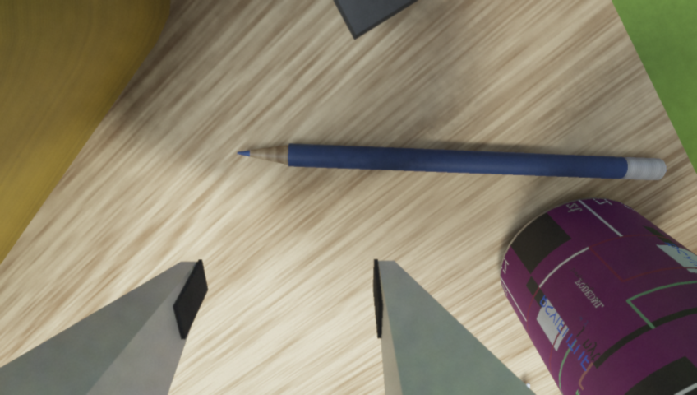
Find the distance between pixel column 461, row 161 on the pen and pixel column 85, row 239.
12.9 centimeters
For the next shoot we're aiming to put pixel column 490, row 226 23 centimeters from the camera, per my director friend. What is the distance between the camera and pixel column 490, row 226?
14.2 centimeters
